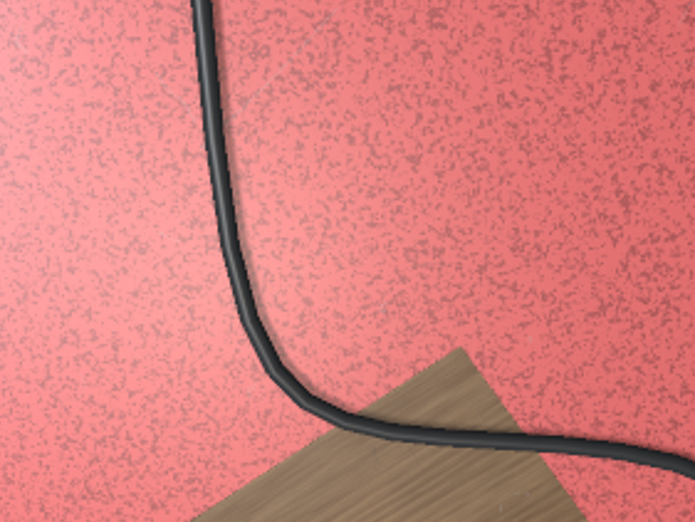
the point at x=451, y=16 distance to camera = 36 centimeters.
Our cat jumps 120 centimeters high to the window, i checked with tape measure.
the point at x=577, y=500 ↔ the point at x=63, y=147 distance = 20 centimeters.
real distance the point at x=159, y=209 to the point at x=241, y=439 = 8 centimeters.
